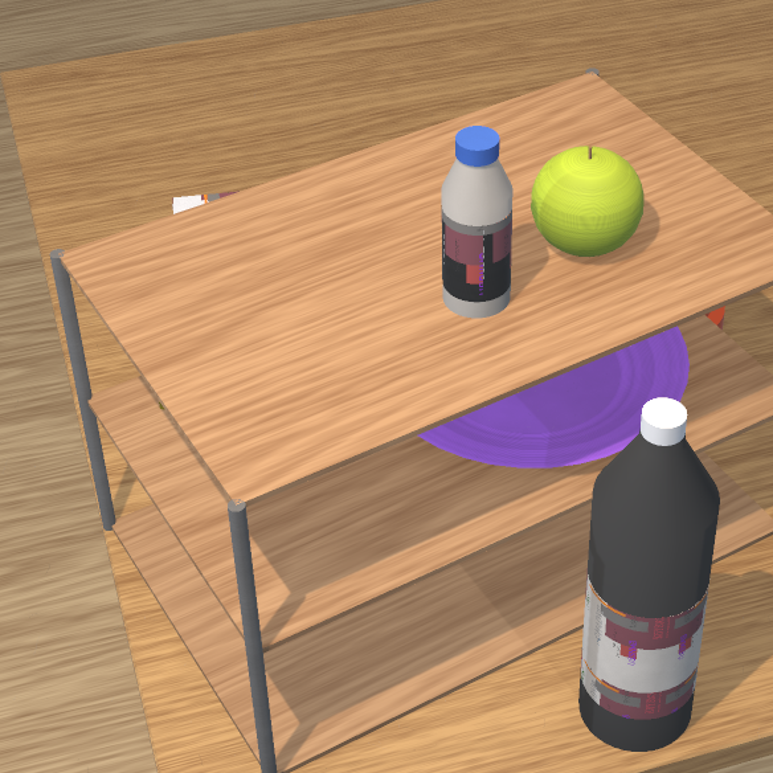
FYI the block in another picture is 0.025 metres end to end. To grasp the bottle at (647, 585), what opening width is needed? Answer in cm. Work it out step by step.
Depth ~ 122.0 cm
Endpoints: (588, 566), (708, 582)
Apparent span = sqrt((708 - 588)**2 + (582 - 566)**2) = 121 px
Focal length ~ 1740 px
Physical span = depth * apparent span / focal length = 122.0 * 121 / 1740 = 8.5 cm
